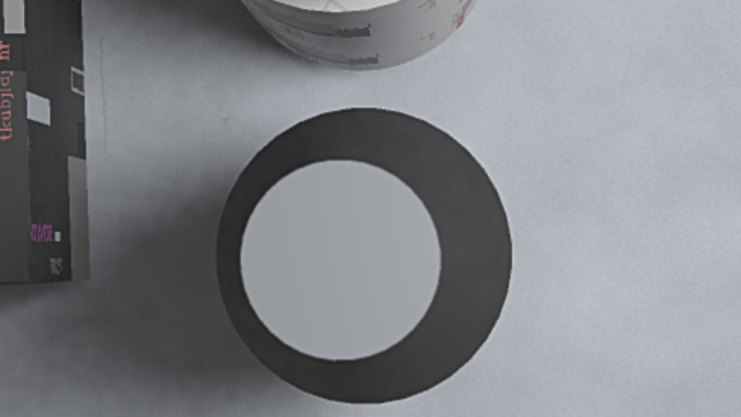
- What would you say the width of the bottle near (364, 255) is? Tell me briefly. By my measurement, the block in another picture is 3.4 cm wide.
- Looks like 5.8 cm.
